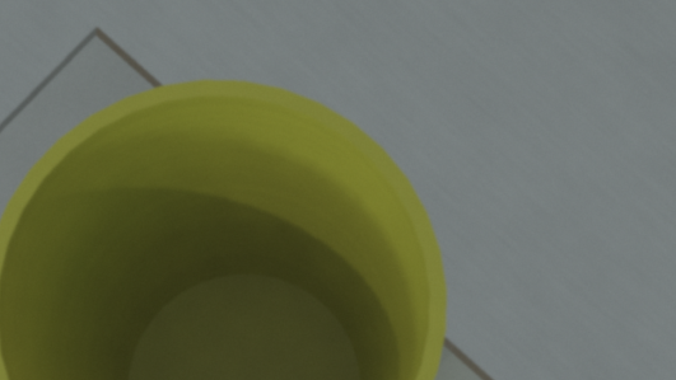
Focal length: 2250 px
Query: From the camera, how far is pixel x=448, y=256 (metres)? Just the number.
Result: 1.384
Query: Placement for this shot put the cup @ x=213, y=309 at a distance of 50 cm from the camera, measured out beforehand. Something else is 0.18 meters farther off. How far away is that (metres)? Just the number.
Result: 0.68
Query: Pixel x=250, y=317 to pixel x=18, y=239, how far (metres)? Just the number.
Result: 0.106
